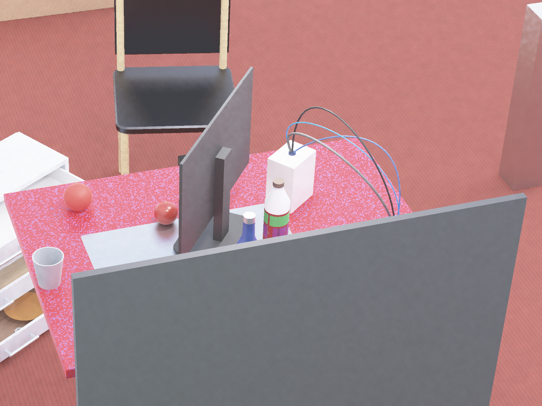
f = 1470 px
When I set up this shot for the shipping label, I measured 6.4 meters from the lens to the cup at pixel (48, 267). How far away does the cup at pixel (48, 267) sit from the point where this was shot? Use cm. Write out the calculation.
Depth ~ 640.0 cm (given)
Answer: 640.0 cm
